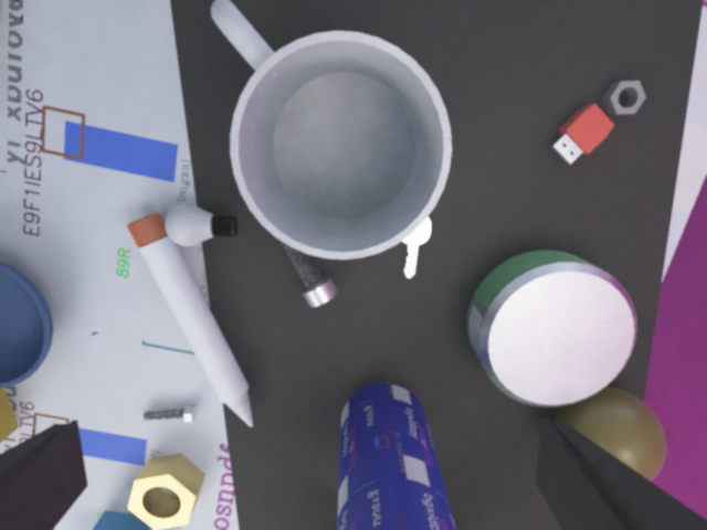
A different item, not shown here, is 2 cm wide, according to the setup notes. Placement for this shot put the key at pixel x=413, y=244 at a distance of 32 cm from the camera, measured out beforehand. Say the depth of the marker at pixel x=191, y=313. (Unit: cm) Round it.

31 cm

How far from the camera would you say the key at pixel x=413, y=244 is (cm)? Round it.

32 cm

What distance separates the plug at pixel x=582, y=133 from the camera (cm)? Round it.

29 cm

